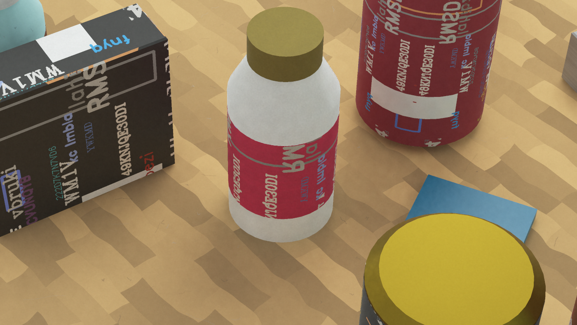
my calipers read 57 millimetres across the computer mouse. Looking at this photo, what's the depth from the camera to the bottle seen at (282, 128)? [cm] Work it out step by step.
Real size: about 4.5 cm
Edges: (227, 124), (338, 124)
Size in the image = 338 - 227 = 111 px
Focal length: about 1330 px
Distance from the camera = focal length * real size / size in the image = 1330 * 4.5 / 111 = 53.9 cm
